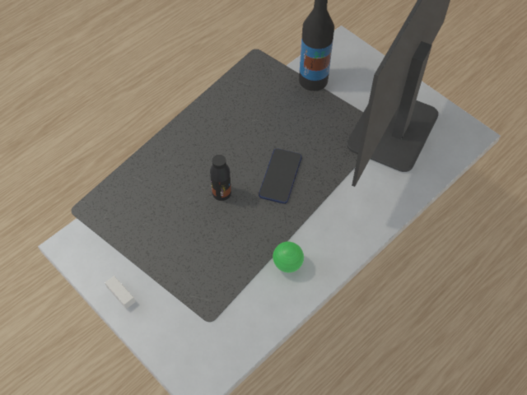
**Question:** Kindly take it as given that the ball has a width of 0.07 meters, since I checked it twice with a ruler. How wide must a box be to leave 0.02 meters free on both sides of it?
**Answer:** Going by the figure you gave, it's 0.11 meters.

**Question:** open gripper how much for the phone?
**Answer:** 0.08 meters wide.

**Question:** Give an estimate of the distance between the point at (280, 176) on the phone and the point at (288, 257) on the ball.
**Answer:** Straight line: 0.27 meters.

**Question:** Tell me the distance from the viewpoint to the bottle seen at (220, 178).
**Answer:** That's 1.66 meters.

